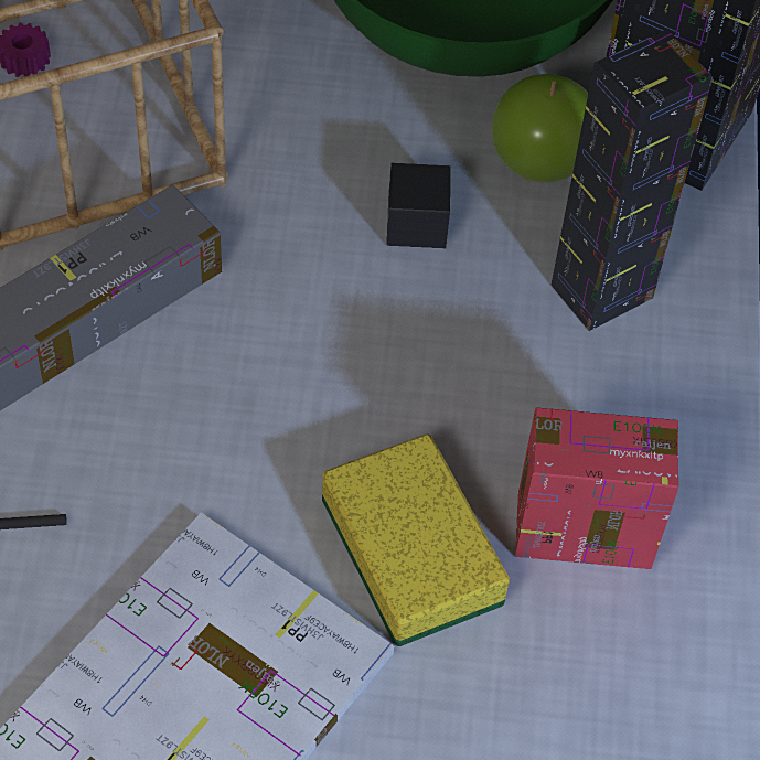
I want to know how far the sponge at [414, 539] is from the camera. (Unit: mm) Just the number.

1002

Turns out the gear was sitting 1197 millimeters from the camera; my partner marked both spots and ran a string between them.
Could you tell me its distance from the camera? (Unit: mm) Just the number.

1197

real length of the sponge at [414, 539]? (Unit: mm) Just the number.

101

